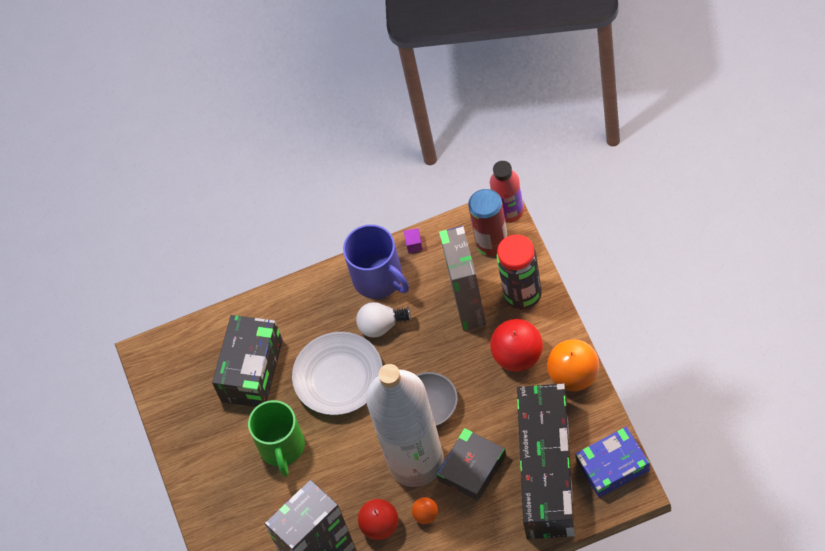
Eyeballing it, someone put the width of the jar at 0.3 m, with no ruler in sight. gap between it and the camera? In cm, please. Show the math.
Physical size ≈ 6.1 cm
Edge pixels: (499, 275), (538, 268)
Apparent size = √((538 − 499)² + (275 − 268)²) = 40 px
Focal length ≈ 2140 px
Depth = focal length × physical size ÷ apparent size = 2140 × 6.1 ÷ 40 = 326.4 cm
